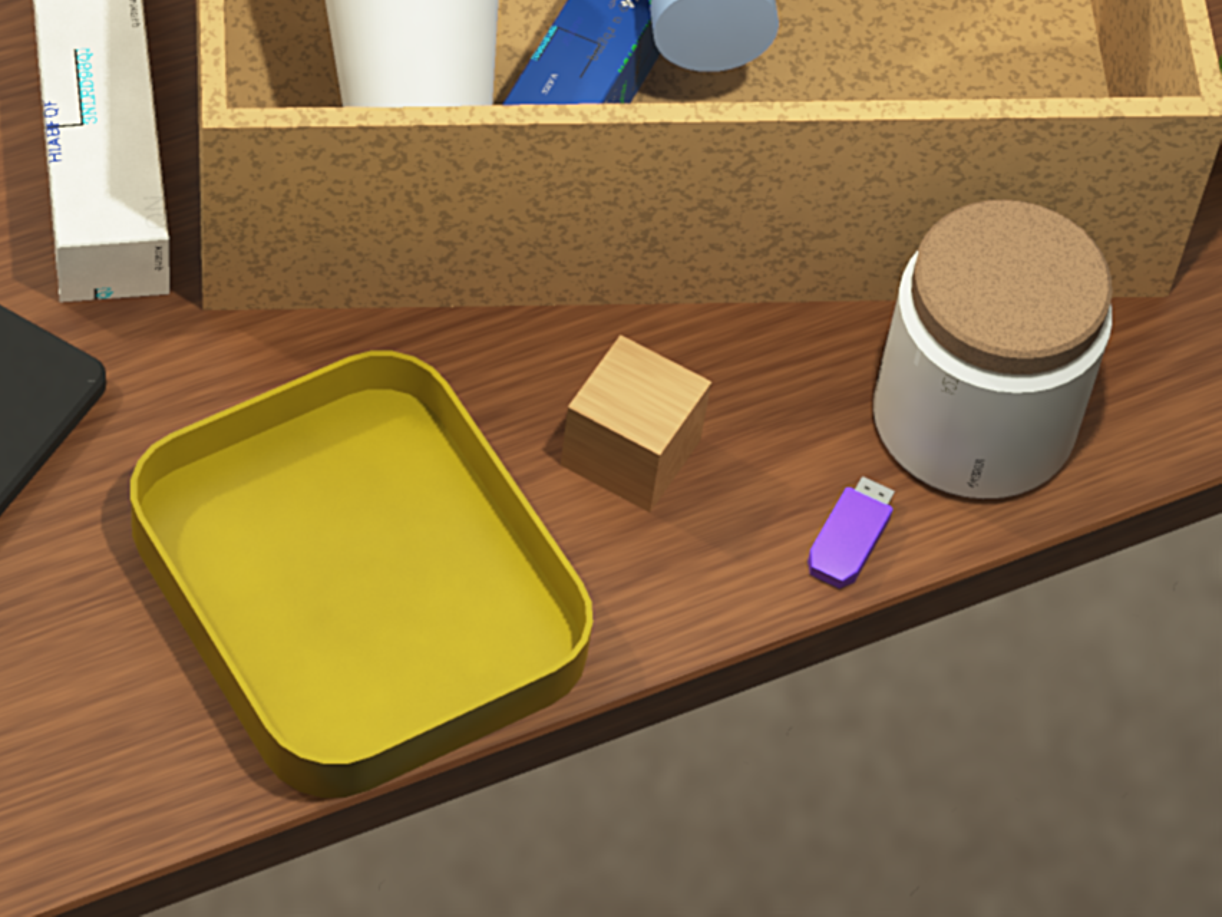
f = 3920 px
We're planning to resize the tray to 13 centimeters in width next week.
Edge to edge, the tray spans 14 centimeters.
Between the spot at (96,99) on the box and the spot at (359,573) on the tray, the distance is 24 centimeters.
